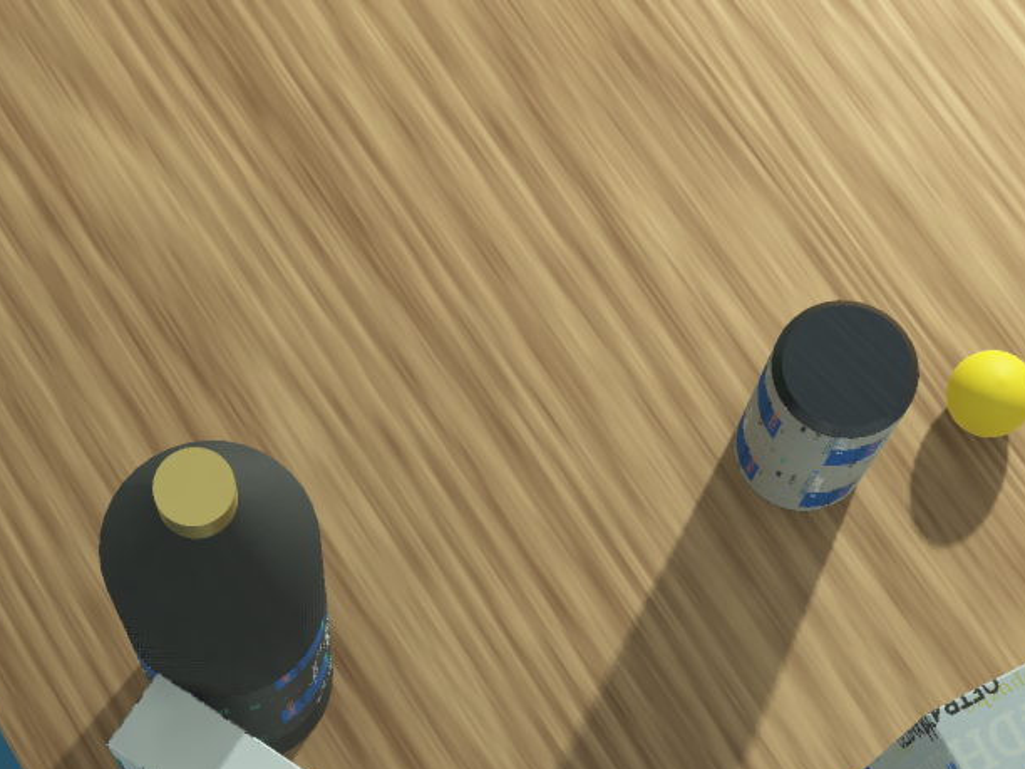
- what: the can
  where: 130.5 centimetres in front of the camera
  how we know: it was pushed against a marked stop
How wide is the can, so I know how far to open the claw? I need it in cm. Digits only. 8.1
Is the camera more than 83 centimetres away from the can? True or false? true
